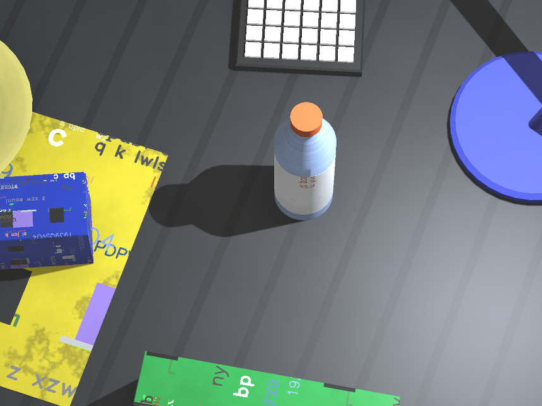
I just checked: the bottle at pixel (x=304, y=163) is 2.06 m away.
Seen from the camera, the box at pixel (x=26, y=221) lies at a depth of 2.1 m.
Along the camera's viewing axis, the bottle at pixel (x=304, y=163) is 2.06 m out.
